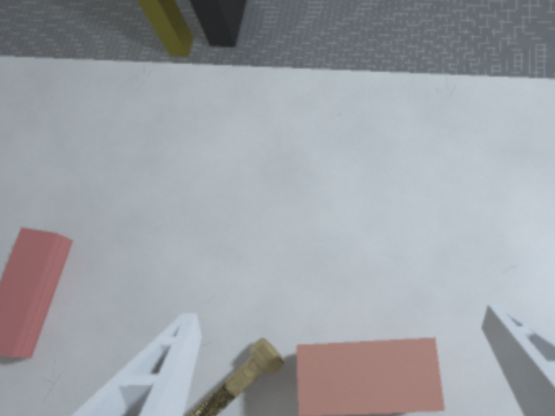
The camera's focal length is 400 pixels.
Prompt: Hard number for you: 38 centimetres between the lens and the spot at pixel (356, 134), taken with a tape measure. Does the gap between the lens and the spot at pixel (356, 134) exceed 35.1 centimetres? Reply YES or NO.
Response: YES

